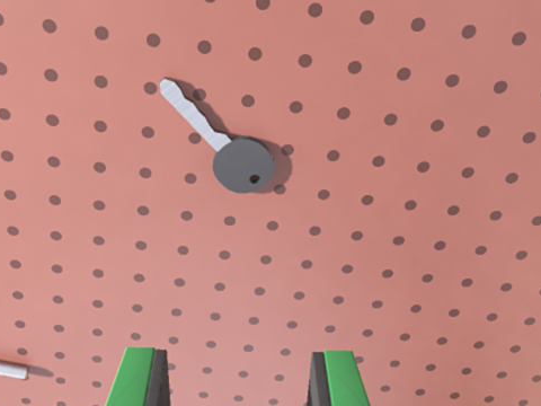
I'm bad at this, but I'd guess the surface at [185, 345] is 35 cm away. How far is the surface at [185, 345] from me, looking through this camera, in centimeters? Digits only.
27.4
